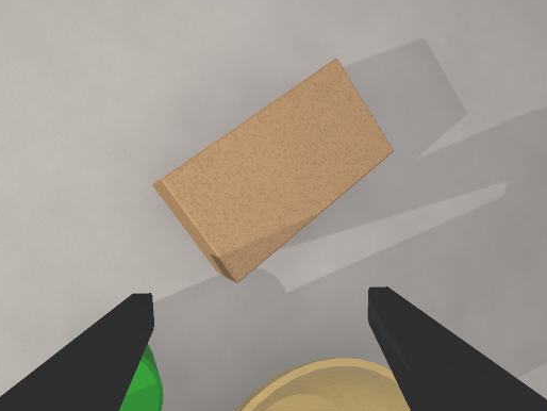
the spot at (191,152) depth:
17.8cm
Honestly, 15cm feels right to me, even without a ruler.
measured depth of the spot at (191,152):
17.8cm
